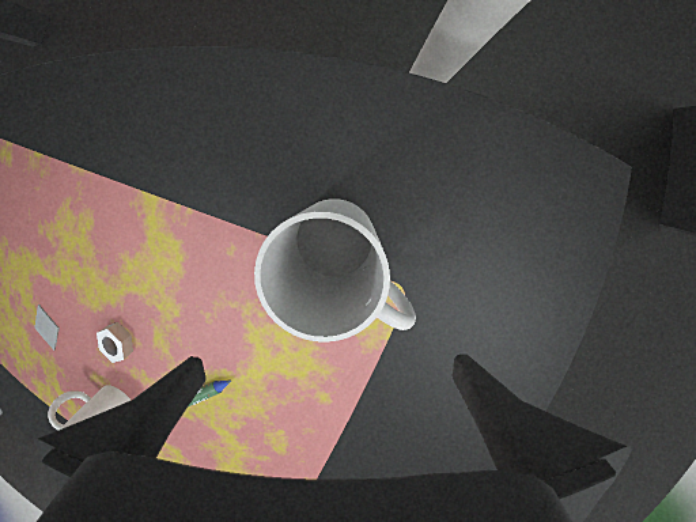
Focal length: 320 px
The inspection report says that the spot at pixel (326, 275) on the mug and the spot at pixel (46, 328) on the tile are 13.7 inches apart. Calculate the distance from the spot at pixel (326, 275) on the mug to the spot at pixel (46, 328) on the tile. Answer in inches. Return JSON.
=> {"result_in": 13.7}
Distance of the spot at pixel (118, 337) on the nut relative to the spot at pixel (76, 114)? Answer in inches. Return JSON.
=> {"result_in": 8.5}
